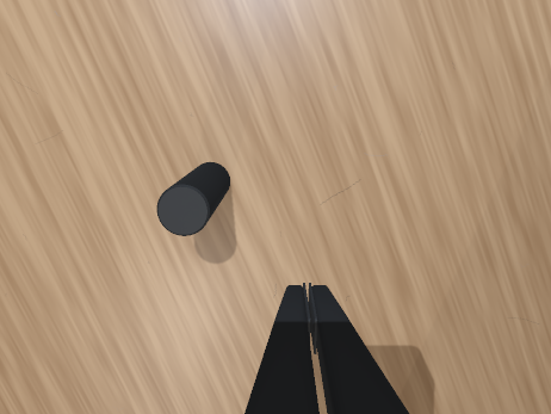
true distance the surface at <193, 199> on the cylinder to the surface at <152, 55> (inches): 3.9
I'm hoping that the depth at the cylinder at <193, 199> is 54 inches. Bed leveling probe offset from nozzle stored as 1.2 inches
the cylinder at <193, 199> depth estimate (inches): 6.6
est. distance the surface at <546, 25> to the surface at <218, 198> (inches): 7.8
